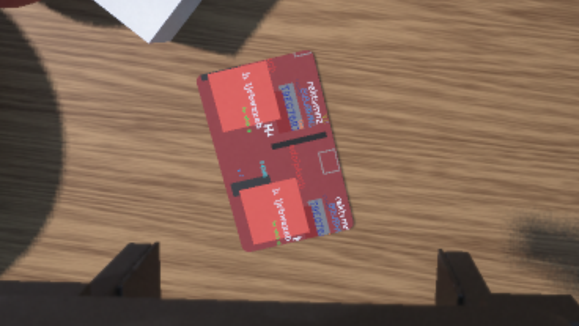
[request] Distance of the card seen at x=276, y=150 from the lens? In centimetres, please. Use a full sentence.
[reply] The depth of the card seen at x=276, y=150 is 26.2 centimeters.
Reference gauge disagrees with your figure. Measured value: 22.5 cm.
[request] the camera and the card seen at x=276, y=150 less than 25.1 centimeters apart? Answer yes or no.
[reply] Yes
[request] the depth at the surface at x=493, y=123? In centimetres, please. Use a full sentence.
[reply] The z-distance from the camera to the surface at x=493, y=123 is 21.6 centimeters.
